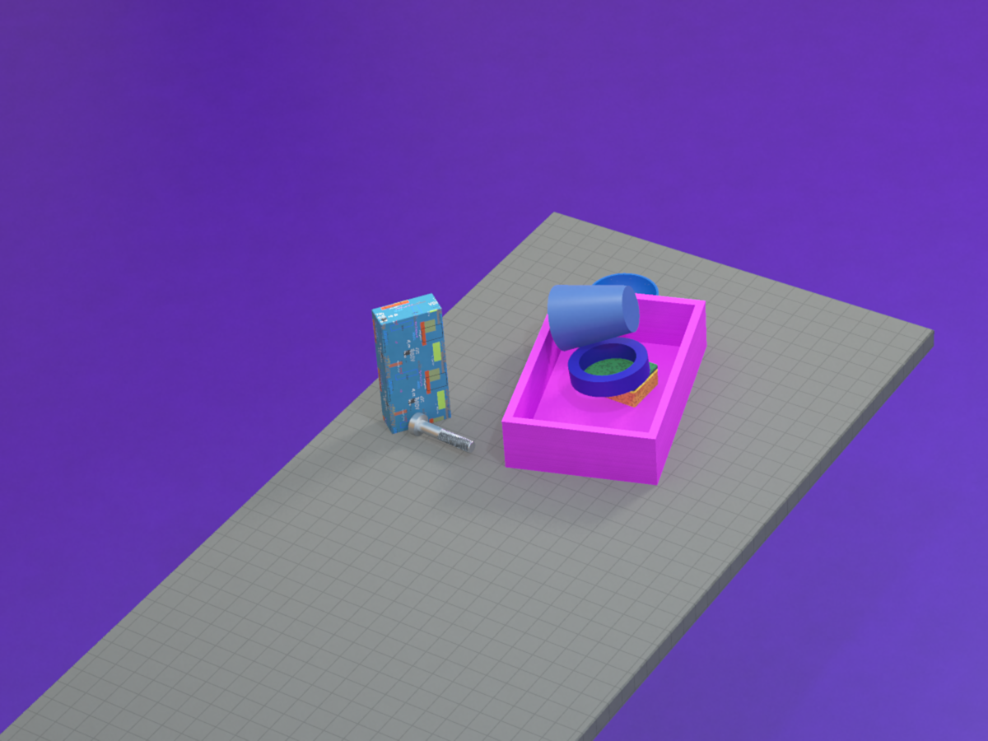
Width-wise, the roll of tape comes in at 0.3 ft.
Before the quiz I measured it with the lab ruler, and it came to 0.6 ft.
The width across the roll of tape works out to 0.6 ft.
